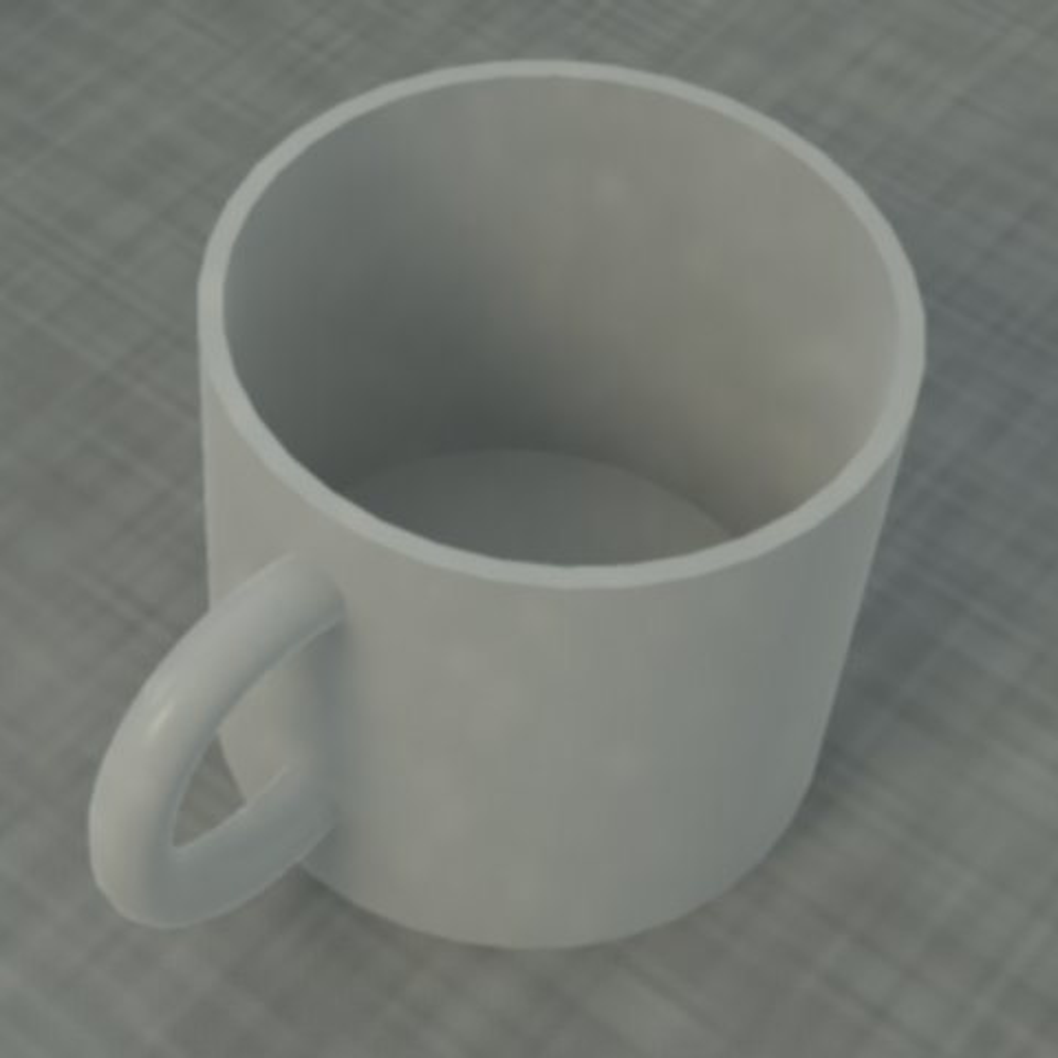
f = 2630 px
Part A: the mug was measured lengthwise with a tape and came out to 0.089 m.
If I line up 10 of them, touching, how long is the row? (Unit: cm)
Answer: 89 cm
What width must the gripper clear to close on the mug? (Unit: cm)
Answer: 6.3 cm
